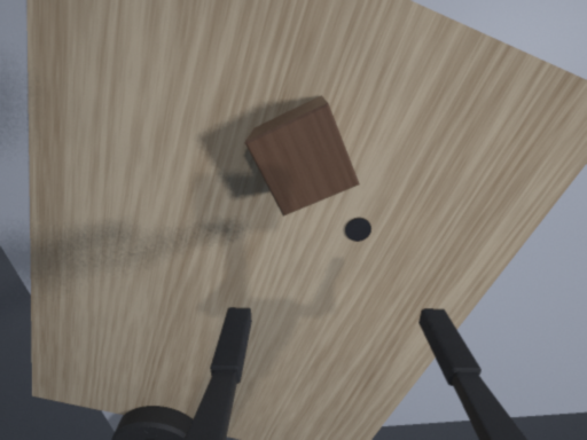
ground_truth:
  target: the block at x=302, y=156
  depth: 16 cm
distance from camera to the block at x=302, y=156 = 16 cm
